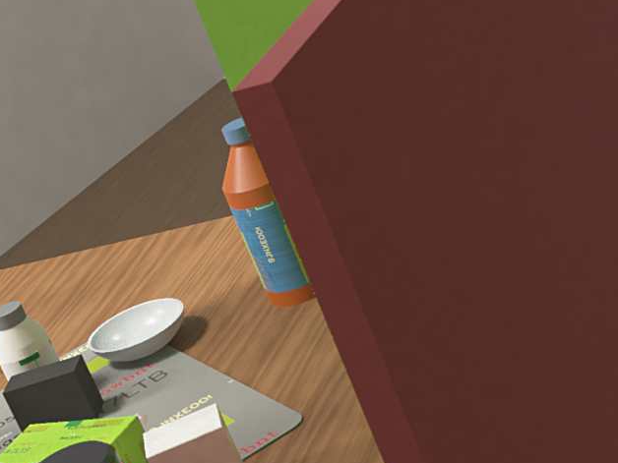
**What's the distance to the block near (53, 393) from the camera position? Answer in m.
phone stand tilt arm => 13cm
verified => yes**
approx. 1.445 metres

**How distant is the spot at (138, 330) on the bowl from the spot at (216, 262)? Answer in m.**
approx. 0.147 metres

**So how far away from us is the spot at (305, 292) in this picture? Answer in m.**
approx. 1.521 metres

